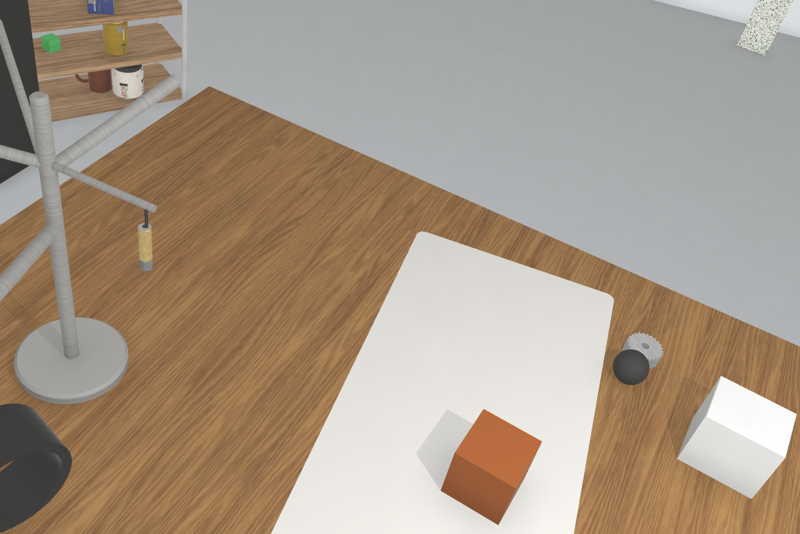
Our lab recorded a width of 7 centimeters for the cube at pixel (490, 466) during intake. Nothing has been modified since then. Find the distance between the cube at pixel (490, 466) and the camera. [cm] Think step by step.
Actual size = 7.0 cm (given)
Endpoints: (457, 448), (521, 483)
Size in the image = √((521 - 457)² + (483 - 448)²) = 73 px
Focal length ≈ 850 px
Depth = focal length × actual size / size in the image = 850 × 7.0 / 73 = 81.5 cm
